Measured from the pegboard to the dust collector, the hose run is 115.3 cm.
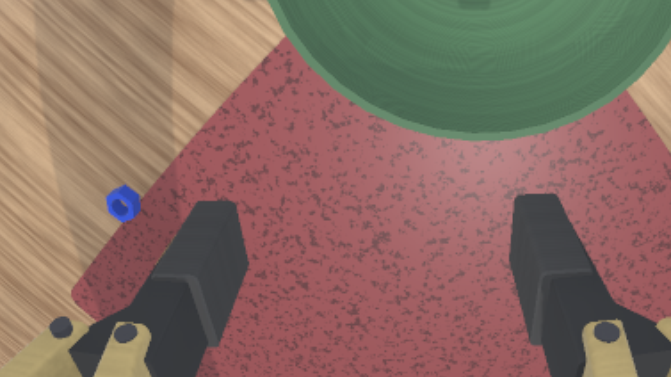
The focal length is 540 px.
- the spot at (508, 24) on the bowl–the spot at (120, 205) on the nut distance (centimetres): 21.2
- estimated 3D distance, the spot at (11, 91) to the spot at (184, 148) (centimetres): 11
